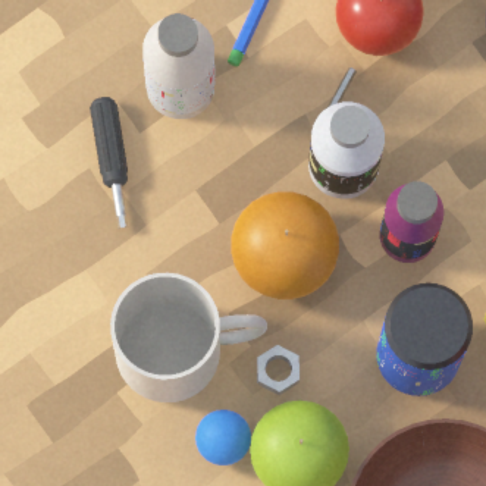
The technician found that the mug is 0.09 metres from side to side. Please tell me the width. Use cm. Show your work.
True size ≈ 9.0 cm (from the question)
No estimate is needed, so the answer is 9.0 cm.
